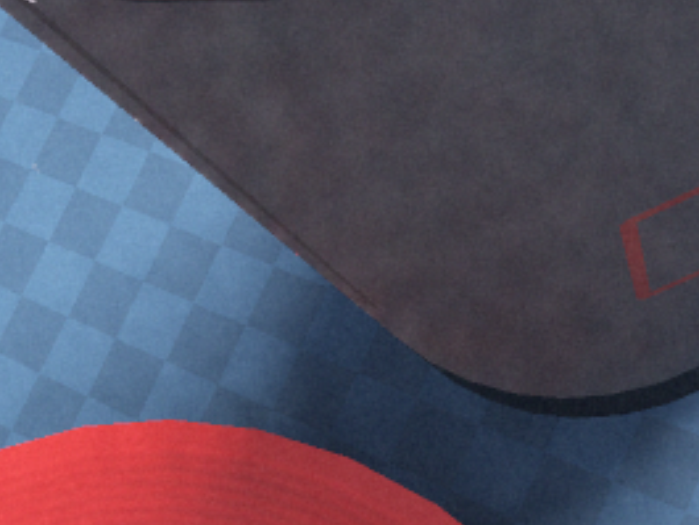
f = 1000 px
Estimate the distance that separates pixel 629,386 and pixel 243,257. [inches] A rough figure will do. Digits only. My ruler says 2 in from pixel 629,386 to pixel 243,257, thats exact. 2
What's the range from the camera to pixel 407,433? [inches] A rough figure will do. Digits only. 4
